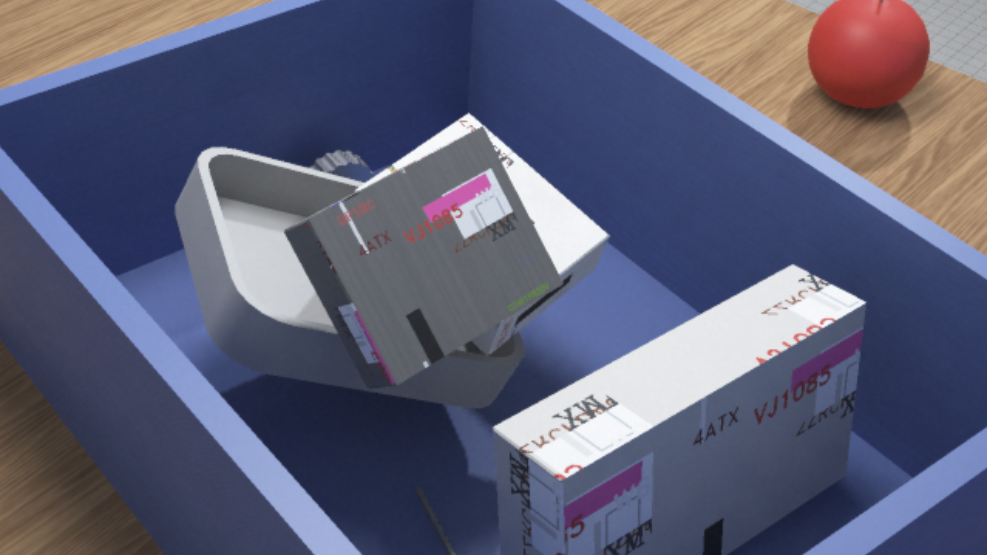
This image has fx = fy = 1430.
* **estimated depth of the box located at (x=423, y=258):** 544 millimeters.
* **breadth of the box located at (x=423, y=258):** 89 millimeters.
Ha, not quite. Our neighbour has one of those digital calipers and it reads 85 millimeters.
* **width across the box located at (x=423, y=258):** 85 millimeters.
